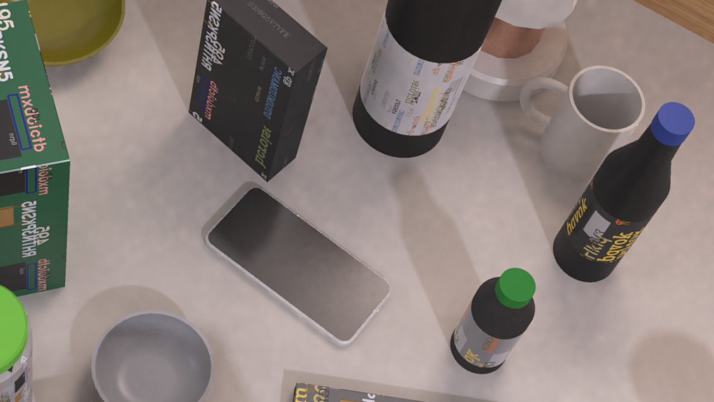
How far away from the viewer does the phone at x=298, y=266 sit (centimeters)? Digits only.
131.4

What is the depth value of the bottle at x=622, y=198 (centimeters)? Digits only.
124.8

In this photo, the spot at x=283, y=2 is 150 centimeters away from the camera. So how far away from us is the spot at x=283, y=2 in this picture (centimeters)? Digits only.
150

